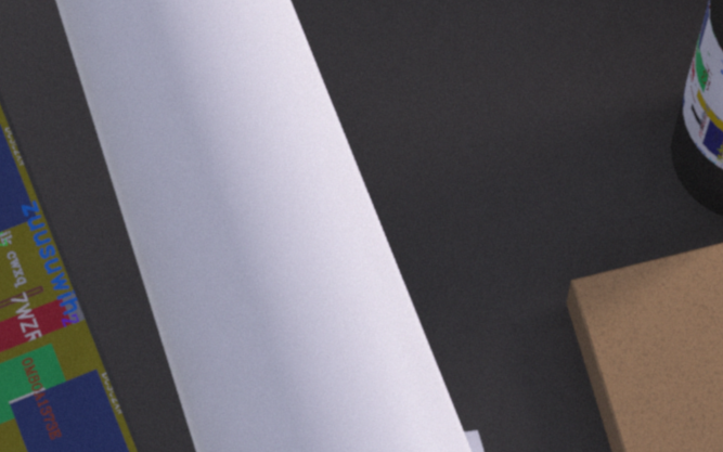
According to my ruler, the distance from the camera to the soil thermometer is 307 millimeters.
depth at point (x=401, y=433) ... 361 millimeters
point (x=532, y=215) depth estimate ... 798 millimeters
